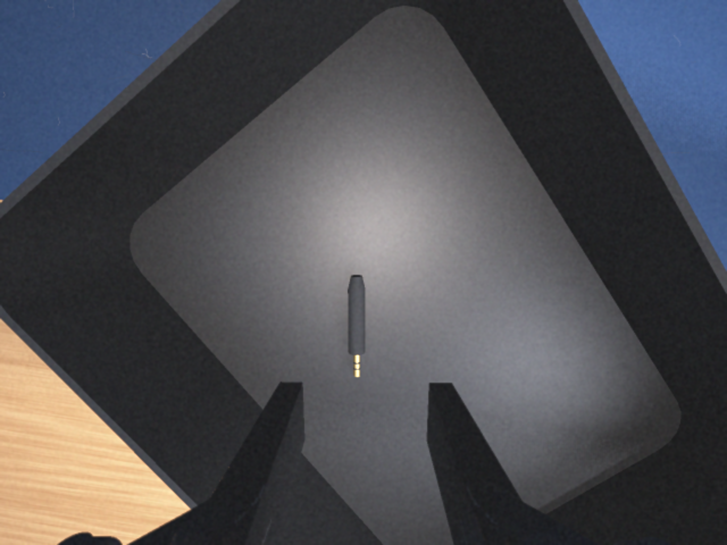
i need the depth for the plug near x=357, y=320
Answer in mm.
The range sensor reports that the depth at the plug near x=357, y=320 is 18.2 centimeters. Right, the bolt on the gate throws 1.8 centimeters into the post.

182 millimetres

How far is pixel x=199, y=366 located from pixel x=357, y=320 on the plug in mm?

approx. 89 millimetres

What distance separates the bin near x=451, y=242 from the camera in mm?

approx. 183 millimetres

